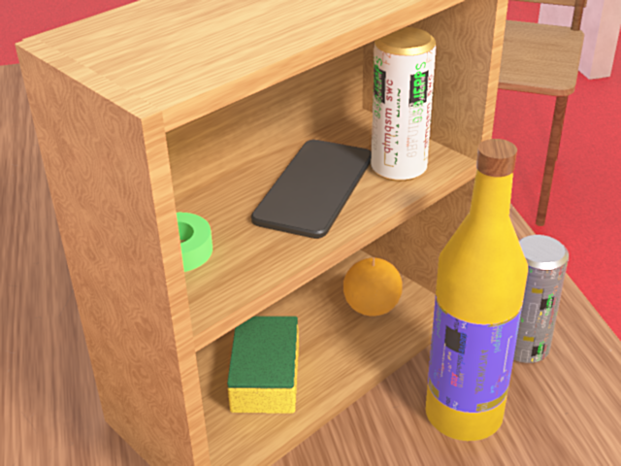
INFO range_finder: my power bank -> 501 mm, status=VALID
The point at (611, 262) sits 2441 mm from the camera.
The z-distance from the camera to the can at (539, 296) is 846 mm.
